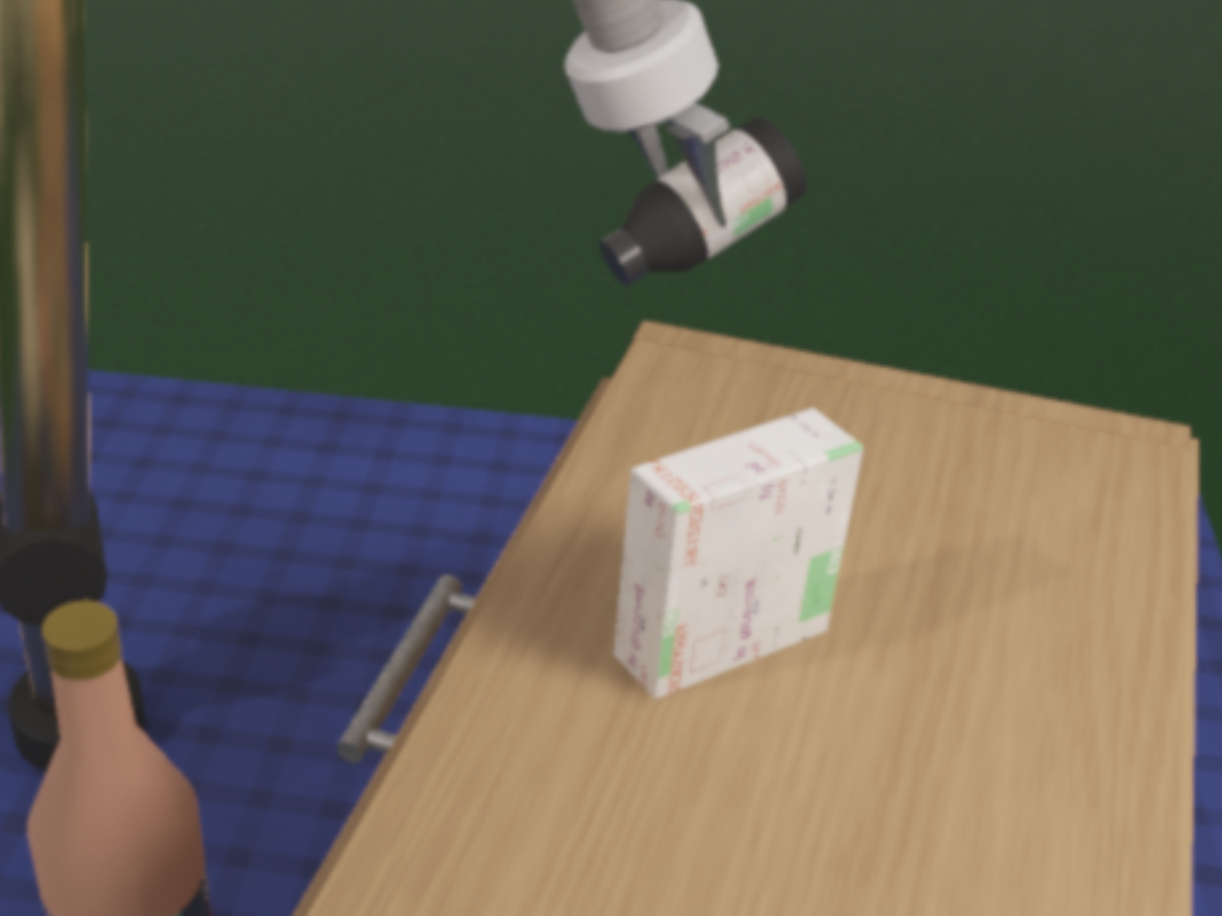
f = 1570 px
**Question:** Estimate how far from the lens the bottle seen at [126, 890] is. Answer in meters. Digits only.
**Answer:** 0.68

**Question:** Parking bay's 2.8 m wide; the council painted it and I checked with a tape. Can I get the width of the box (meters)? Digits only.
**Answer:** 0.08

